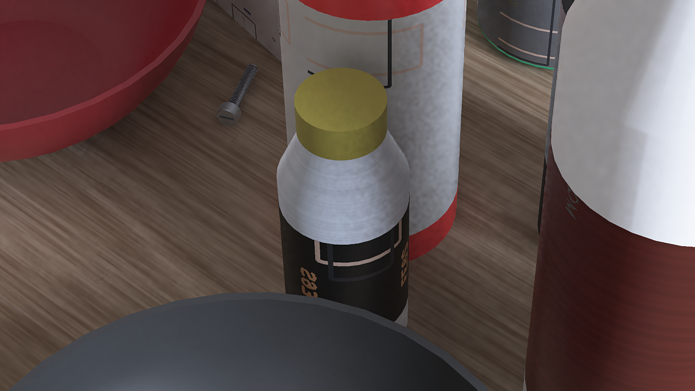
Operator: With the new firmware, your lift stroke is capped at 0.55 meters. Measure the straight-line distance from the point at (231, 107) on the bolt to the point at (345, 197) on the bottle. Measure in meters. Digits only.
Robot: 0.154
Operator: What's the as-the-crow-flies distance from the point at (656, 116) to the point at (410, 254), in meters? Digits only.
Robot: 0.228
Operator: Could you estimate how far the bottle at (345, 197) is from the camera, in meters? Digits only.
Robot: 0.495
